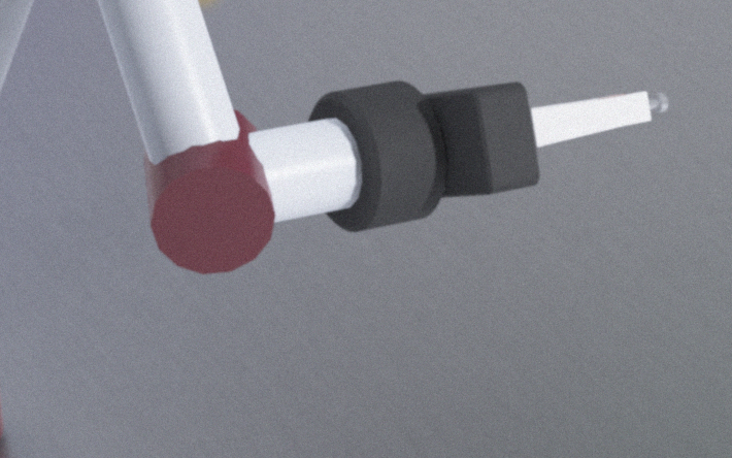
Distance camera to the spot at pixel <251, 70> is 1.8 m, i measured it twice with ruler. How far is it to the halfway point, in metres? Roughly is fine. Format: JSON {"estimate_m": 0.9}
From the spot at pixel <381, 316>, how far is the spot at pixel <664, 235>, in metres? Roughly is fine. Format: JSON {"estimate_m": 0.2}
